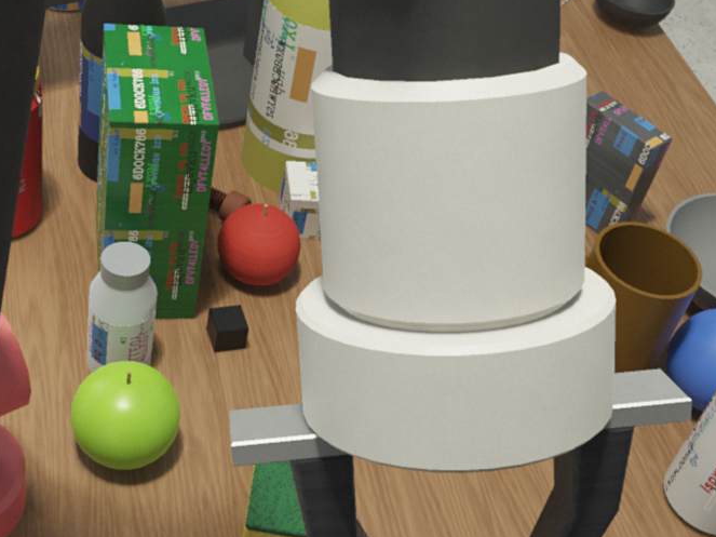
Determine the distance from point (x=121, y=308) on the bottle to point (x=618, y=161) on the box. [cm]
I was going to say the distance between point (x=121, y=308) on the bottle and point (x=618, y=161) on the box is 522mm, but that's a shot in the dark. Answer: 41.9 cm
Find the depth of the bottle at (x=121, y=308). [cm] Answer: 72.5 cm
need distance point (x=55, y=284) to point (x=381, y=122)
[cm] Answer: 62.9 cm
